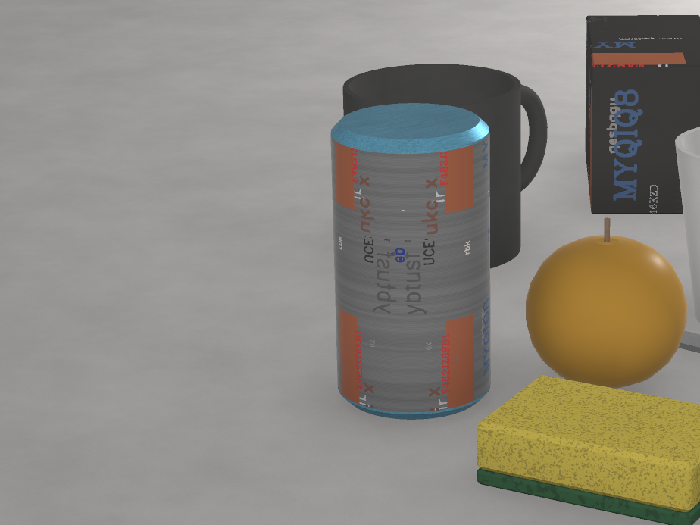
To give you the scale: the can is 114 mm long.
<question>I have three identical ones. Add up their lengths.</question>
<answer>342 mm.</answer>
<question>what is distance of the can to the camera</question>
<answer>About 740 mm.</answer>
